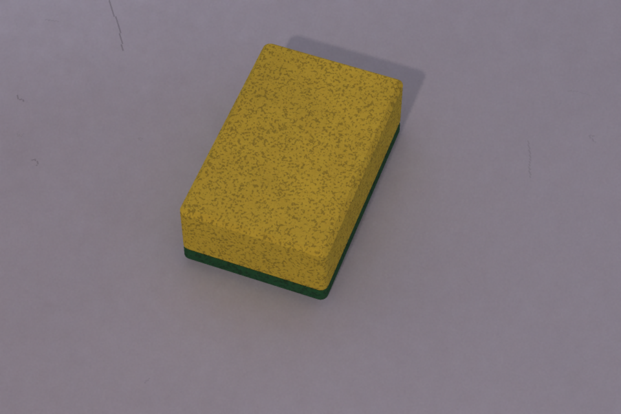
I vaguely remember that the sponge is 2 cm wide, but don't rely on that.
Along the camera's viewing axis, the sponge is 67 cm out.
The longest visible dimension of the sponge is 10 cm.
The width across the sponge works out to 7 cm.
